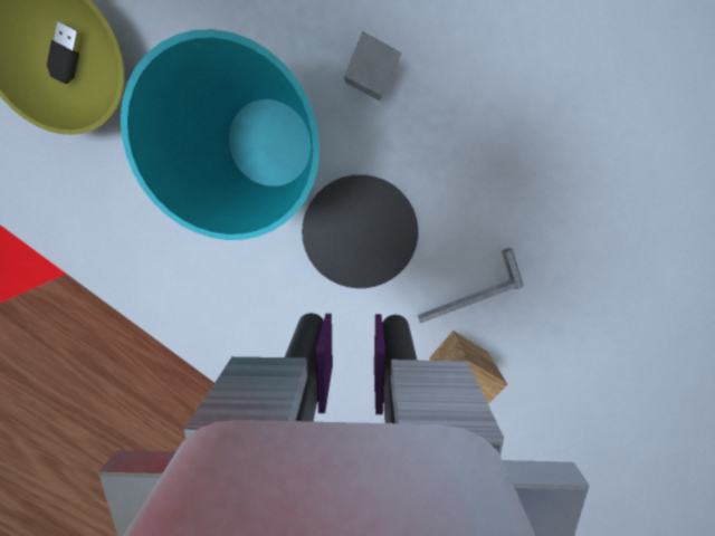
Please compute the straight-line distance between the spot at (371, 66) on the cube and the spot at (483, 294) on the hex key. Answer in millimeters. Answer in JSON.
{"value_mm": 184}
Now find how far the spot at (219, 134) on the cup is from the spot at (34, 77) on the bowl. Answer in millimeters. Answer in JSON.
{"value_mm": 127}
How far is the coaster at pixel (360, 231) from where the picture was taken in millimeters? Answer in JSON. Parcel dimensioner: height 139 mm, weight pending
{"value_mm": 265}
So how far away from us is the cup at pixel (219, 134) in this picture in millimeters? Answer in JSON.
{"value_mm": 231}
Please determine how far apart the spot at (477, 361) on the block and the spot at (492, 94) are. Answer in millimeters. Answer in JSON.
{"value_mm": 193}
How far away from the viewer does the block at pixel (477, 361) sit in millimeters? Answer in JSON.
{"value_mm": 267}
